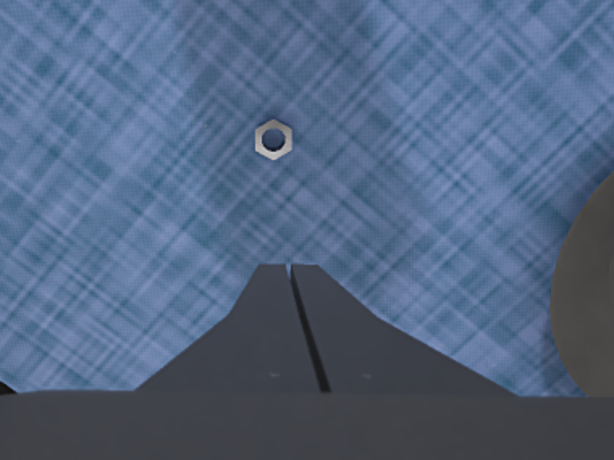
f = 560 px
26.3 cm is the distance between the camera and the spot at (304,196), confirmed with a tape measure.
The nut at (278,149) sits 24.7 cm from the camera.
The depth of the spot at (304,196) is 26.3 cm.
